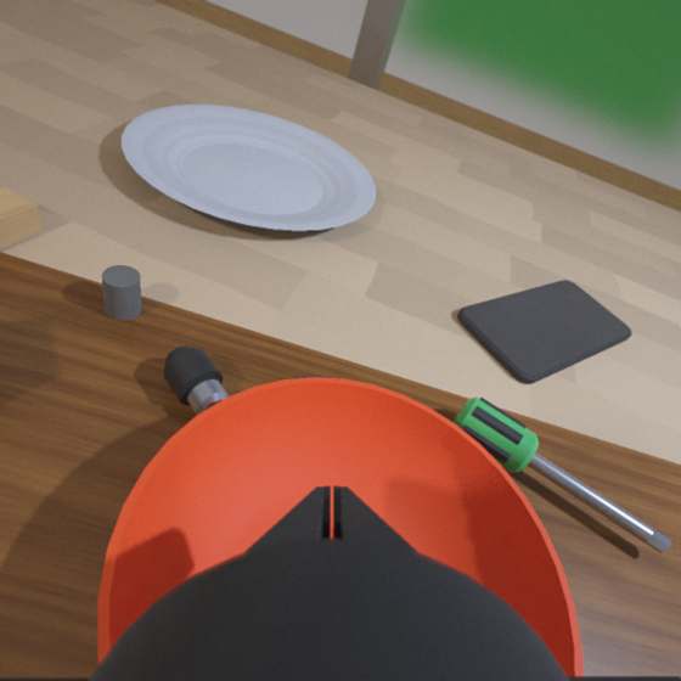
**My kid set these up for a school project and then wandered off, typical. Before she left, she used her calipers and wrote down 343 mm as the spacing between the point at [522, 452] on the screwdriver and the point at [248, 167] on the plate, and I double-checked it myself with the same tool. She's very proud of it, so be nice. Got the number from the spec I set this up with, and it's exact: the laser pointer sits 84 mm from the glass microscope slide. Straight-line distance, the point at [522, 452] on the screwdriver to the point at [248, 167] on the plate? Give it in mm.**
343

